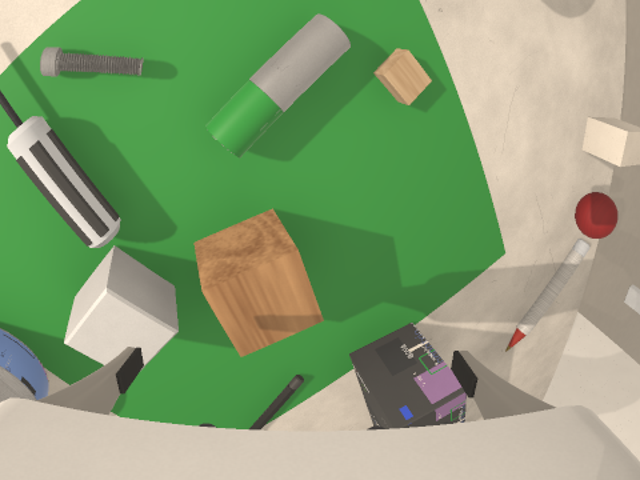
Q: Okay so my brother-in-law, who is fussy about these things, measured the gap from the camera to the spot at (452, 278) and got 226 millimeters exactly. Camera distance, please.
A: 226 millimeters
